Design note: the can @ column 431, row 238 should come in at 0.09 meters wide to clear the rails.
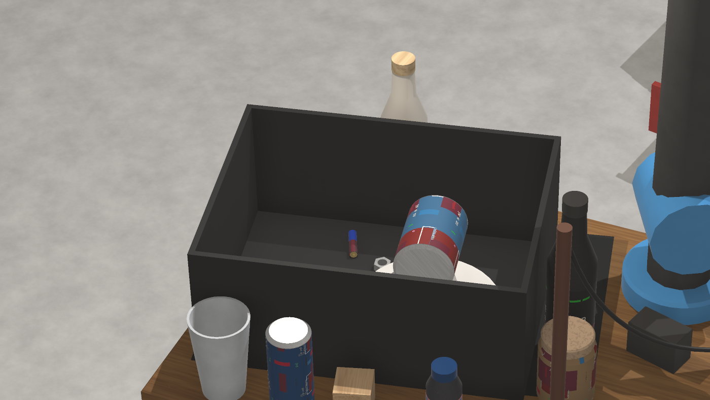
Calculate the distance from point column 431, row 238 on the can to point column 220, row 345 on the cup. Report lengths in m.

Around 0.28 meters.

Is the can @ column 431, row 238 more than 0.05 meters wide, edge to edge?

Yes.

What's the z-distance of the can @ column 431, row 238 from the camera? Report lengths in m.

Around 2.76 meters.

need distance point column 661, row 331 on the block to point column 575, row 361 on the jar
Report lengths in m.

Around 0.14 meters.

